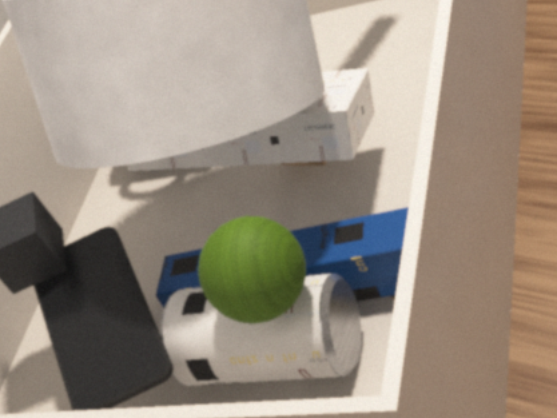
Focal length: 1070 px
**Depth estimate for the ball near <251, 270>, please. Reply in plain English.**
Around 0.636 metres.

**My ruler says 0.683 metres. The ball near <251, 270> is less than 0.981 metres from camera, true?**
yes

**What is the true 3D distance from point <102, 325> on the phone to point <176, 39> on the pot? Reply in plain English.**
0.228 metres

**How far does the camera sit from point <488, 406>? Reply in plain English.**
That's 0.661 metres.

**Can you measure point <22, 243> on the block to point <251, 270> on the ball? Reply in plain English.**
It comes to 0.204 metres.

